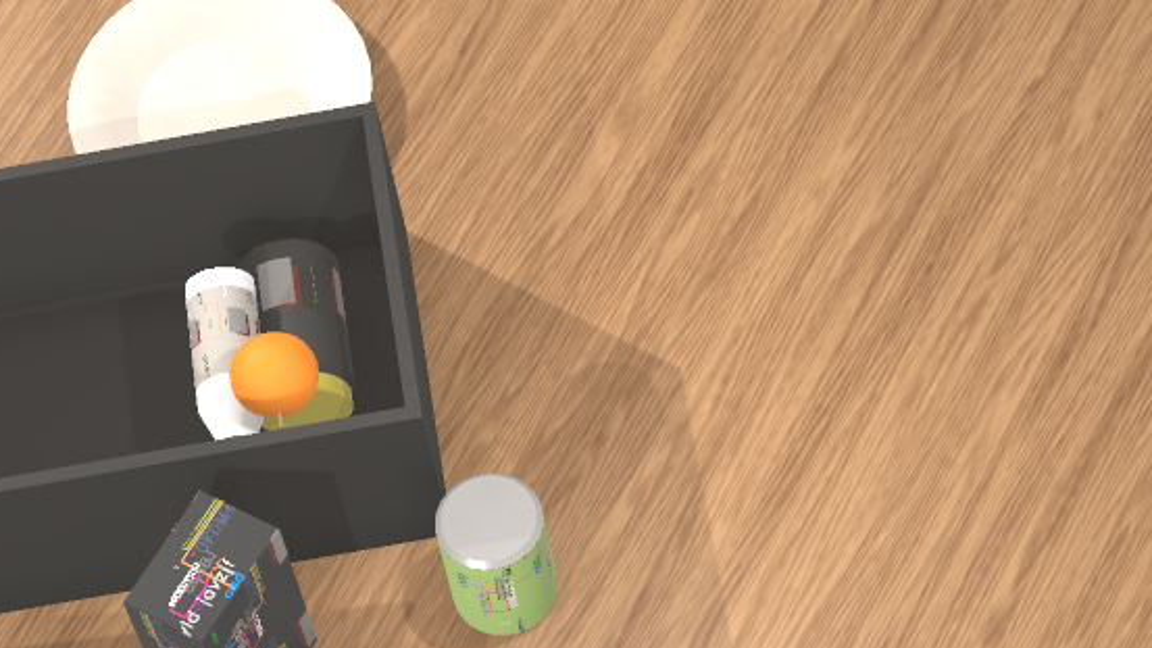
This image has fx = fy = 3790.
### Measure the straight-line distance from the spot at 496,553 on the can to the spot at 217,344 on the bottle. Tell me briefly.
Roughly 0.26 m in a straight line.

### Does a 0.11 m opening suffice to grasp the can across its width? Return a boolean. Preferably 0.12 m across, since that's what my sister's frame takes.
true

